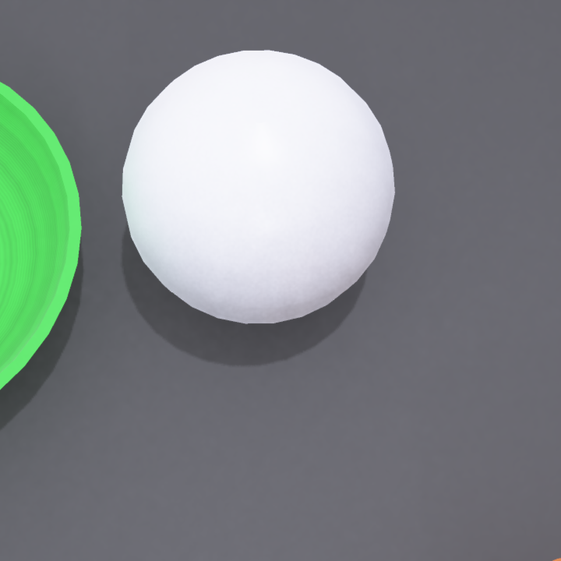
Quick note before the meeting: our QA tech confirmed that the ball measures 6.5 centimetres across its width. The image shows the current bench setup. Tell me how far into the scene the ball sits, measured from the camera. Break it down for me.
Physical span = 6.5 cm (as stated)
Edge pixels: (162, 283), (354, 91)
Span in the image = √((354 − 162)² + (283 − 91)²) = 272 px
Focal length ≈ 1060 px
Depth = focal length × physical span / span in the image = 1060 × 6.5 / 272 = 25.3 cm
